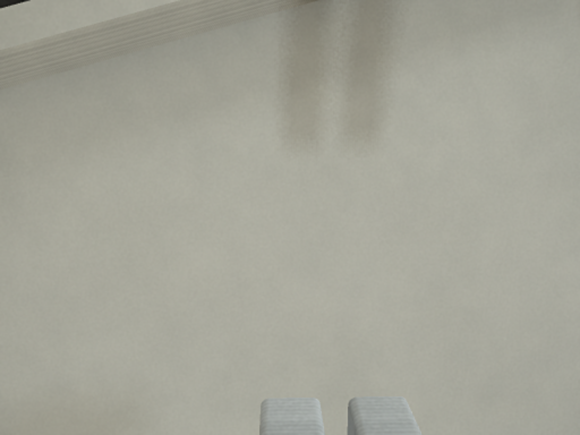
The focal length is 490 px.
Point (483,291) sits 138 millimetres from the camera.
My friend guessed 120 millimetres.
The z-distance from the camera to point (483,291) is 138 millimetres.
